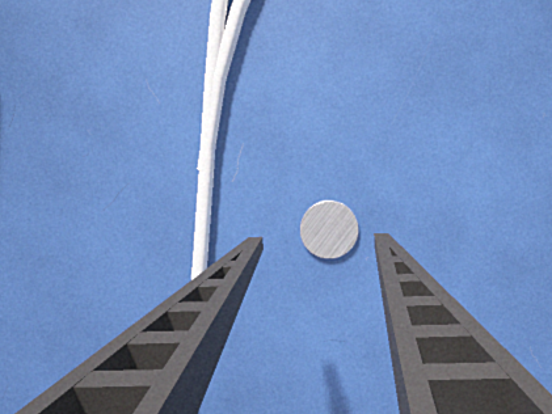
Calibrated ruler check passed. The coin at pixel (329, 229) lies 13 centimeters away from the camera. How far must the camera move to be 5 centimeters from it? 8 centimeters
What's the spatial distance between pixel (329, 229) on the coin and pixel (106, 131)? 7.9 centimeters
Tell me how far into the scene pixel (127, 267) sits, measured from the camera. 14.4 centimeters
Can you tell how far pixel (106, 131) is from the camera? 13.9 centimeters
